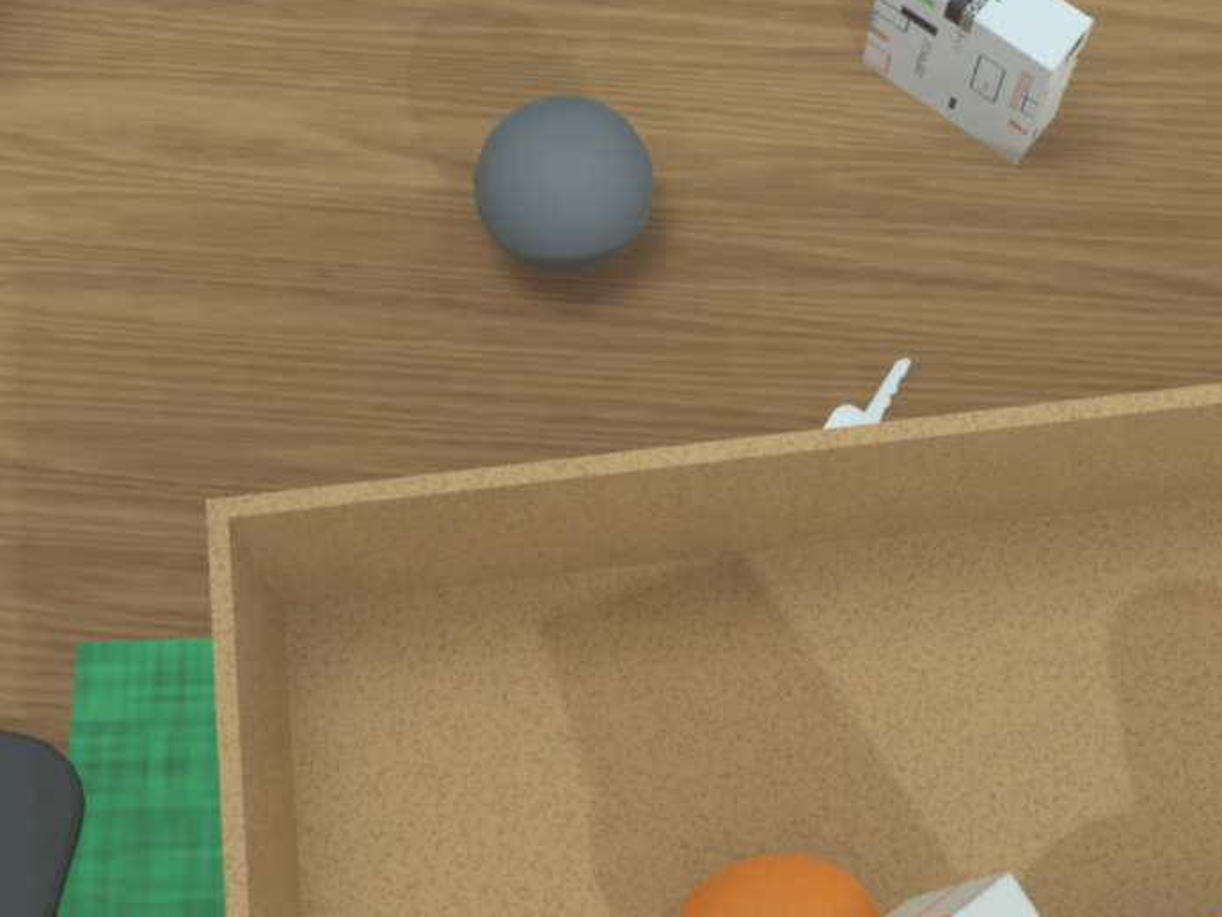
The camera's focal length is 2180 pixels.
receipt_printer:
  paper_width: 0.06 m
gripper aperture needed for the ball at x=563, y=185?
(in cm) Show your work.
Depth ~ 79.1 cm
Endpoints: (500, 120), (627, 247)
Size in the image = sqrt((627 - 500)**2 + (247 - 120)**2) = 180 px
True size = depth * size in the image / focal length = 79.1 * 180 / 2180 = 6.5 cm
